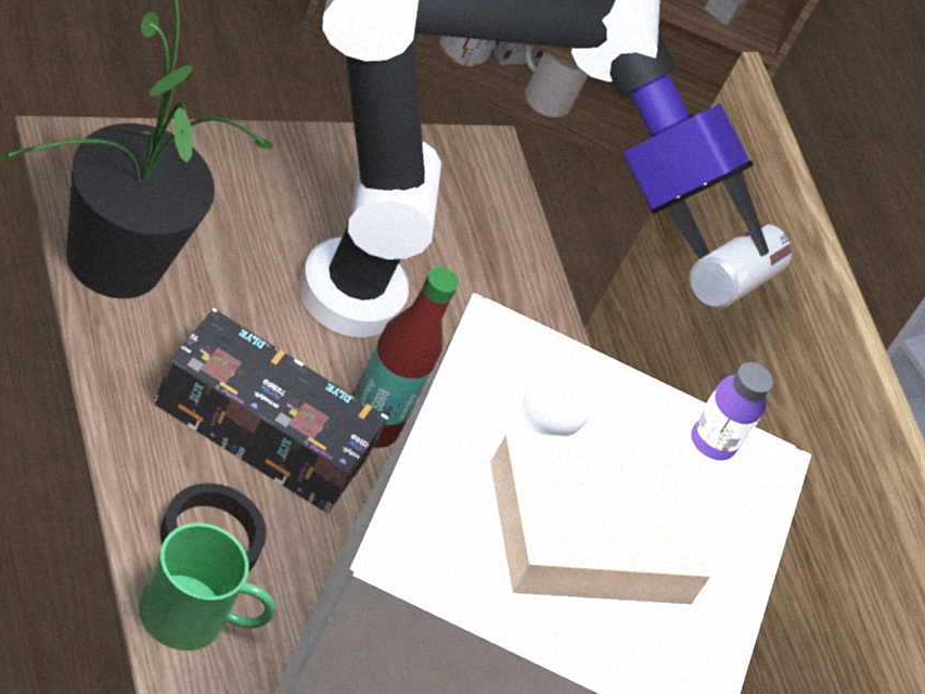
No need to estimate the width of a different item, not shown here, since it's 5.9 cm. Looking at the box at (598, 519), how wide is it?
Approx. 16 cm.

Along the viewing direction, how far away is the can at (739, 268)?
Approx. 266 cm.

